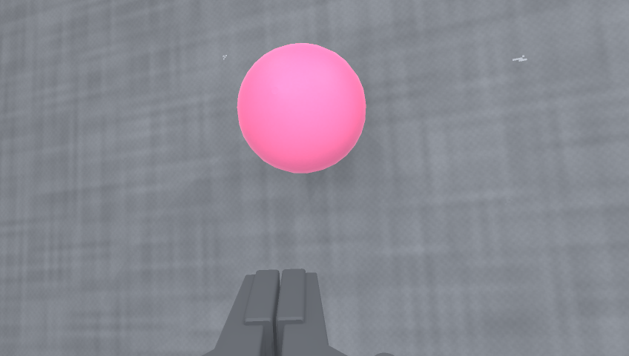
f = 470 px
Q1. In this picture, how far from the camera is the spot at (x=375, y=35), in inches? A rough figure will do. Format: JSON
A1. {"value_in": 7}

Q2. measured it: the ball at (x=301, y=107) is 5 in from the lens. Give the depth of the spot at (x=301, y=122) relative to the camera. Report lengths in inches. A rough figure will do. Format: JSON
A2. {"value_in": 5}

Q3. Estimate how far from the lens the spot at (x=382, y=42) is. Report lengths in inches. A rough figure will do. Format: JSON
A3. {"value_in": 6}

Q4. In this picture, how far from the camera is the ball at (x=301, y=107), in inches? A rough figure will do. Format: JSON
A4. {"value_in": 5}

